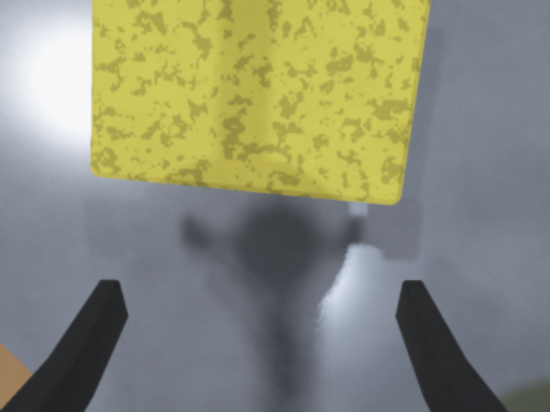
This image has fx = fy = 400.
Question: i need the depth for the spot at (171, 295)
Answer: 17.3 cm

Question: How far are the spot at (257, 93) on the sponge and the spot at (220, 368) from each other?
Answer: 12.3 cm

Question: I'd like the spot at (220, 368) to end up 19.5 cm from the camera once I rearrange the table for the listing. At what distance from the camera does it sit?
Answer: 17.8 cm

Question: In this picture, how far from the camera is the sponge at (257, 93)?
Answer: 12.3 cm

